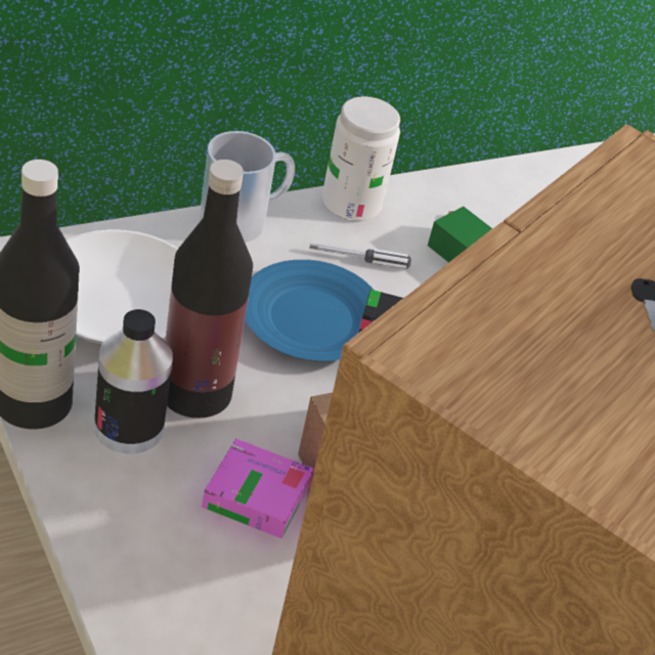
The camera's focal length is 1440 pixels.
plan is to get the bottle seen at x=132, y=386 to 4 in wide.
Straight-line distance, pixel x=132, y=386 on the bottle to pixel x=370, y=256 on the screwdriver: 16.7 in.
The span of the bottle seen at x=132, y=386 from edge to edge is 2.7 in.
